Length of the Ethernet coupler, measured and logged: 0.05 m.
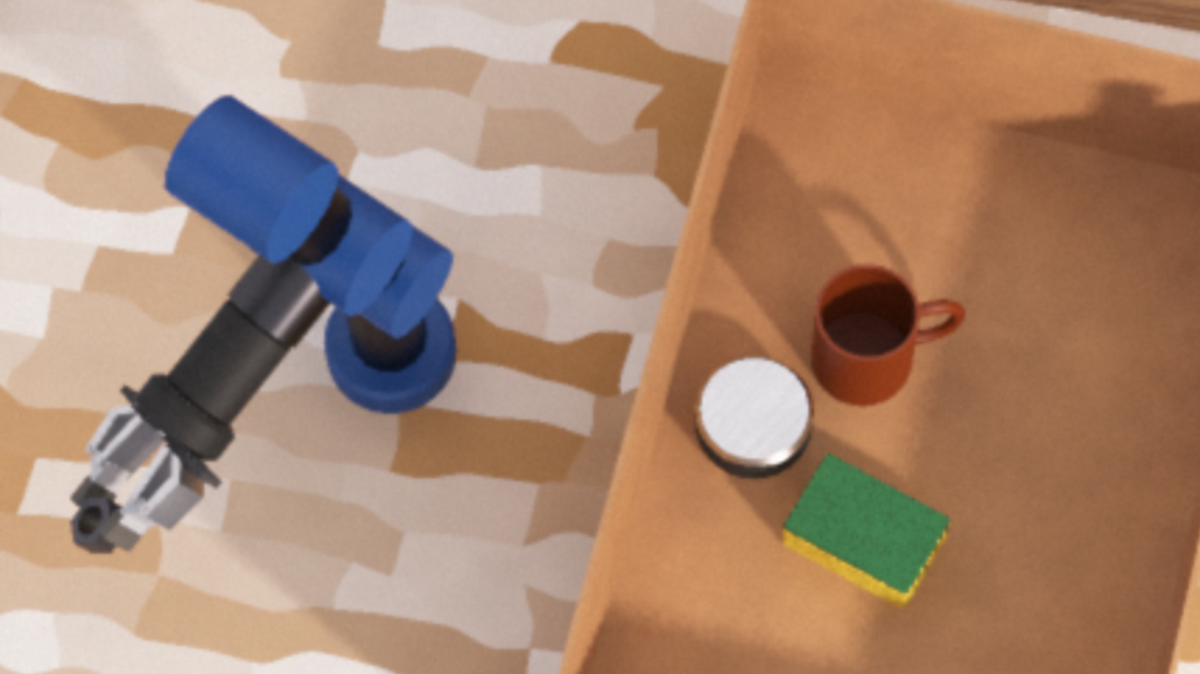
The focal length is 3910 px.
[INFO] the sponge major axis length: 0.1 m.
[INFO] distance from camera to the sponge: 2.8 m.
